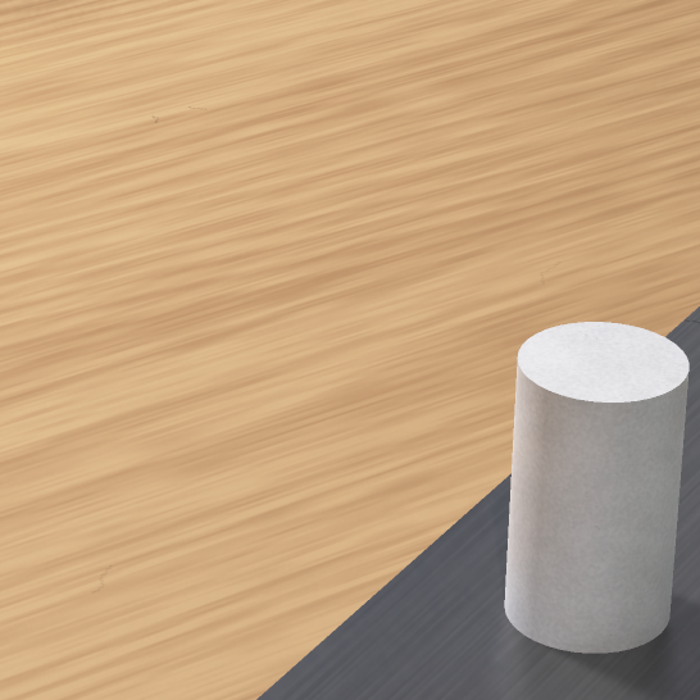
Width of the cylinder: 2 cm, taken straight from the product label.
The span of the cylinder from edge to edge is 2 cm.
